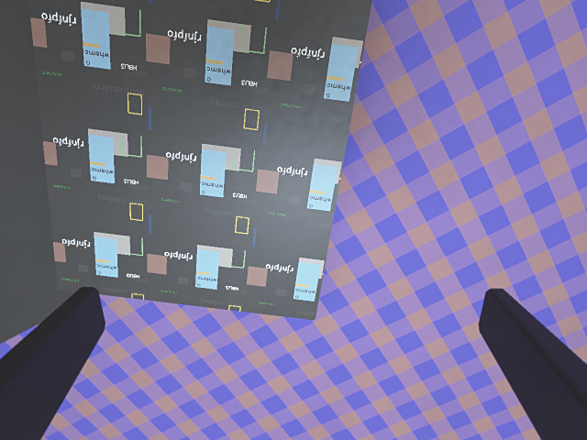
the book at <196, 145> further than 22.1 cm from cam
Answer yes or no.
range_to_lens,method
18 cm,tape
No
